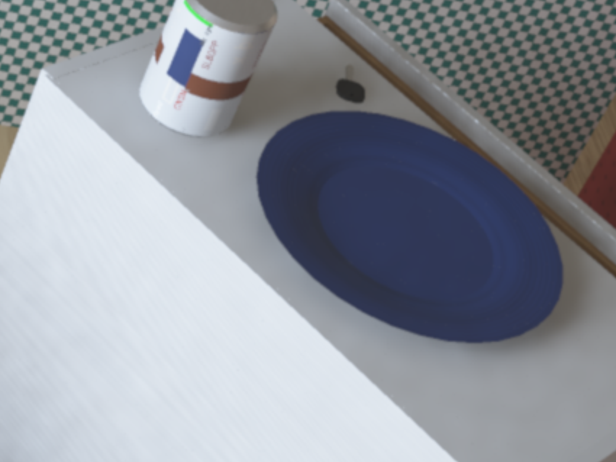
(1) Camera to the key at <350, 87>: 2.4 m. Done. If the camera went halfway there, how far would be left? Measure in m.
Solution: 1.2
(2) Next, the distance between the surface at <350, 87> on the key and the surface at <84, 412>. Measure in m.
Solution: 0.45
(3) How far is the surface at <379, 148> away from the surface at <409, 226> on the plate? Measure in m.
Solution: 0.11
